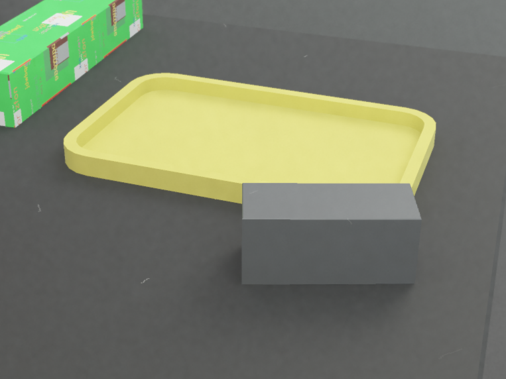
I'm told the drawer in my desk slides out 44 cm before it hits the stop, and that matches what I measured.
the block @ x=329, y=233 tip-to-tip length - 8 cm
